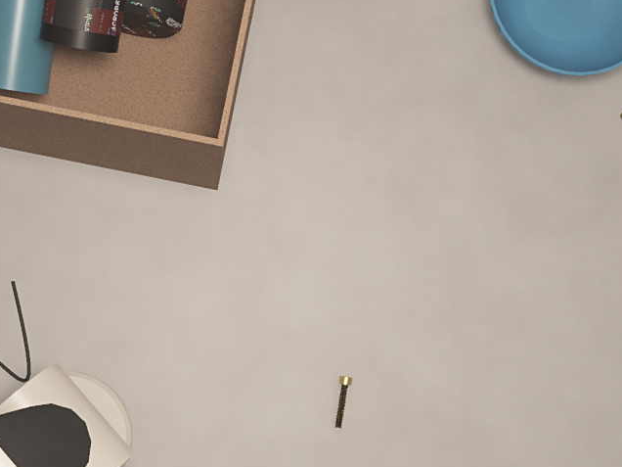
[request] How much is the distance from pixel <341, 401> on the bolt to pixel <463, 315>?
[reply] The Euclidean distance from pixel <341, 401> on the bolt to pixel <463, 315> measures 14.2 centimeters.
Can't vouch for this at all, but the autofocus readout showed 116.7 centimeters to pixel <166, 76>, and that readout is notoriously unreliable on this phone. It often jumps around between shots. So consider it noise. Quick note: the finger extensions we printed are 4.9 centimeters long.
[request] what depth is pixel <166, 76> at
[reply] The distance from the camera to pixel <166, 76> is 109.9 centimeters.
